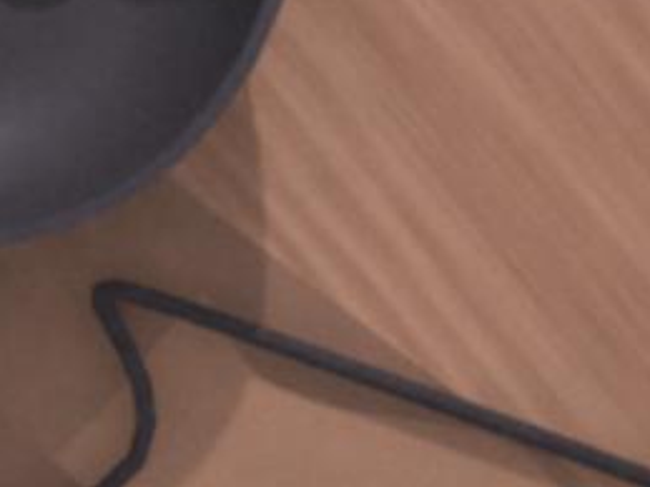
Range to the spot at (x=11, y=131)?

Roughly 7.4 in.

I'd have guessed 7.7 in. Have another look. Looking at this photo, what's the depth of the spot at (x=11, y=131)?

Roughly 7.4 in.

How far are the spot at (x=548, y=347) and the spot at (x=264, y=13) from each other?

Roughly 3.8 in.

